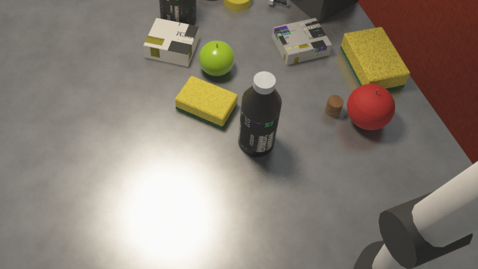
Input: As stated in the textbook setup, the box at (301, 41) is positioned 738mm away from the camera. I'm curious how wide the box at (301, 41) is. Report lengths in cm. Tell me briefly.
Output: 6.8 centimetres
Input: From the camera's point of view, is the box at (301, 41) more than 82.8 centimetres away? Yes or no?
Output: no
